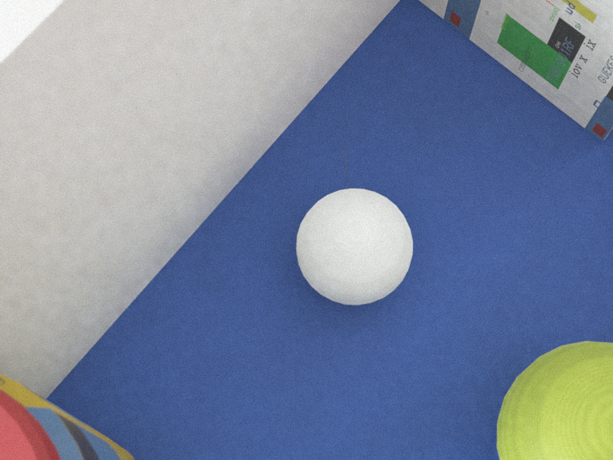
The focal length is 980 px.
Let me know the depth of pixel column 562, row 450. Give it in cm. around 28.3 cm
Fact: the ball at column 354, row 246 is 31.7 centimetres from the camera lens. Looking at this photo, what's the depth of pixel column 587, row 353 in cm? around 29.8 cm
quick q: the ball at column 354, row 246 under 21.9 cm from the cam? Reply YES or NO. NO
